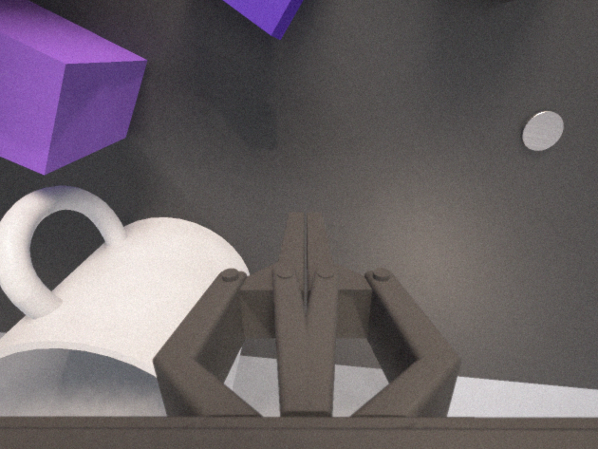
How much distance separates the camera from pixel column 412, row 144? 17.4 centimeters
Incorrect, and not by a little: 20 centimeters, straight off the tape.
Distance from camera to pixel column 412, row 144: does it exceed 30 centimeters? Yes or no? no
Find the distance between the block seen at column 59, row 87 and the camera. 12.6 centimeters
